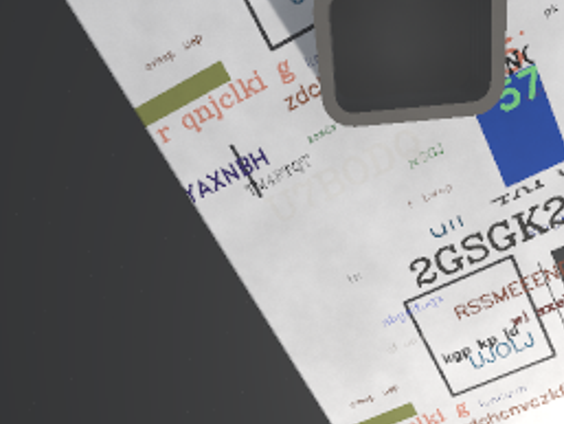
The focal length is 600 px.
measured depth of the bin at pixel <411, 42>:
13 in
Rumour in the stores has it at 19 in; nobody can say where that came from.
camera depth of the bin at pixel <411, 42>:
13 in
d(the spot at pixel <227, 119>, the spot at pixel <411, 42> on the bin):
5 in
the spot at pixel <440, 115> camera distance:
12 in
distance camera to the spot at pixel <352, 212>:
15 in
